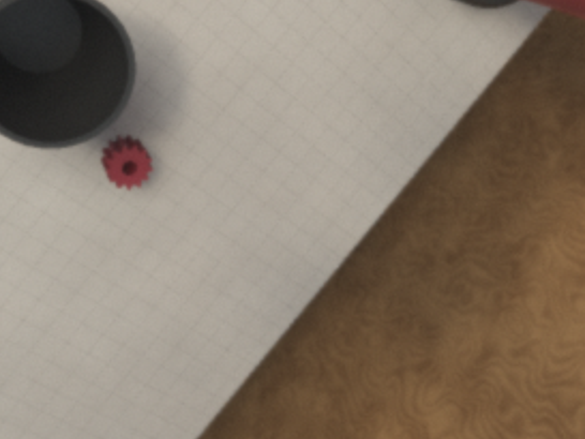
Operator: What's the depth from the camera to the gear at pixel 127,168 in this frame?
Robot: 43.6 cm
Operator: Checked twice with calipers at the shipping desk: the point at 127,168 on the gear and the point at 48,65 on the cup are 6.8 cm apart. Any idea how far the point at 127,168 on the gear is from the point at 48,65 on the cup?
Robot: 6.8 cm
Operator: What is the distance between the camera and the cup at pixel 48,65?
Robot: 40.1 cm
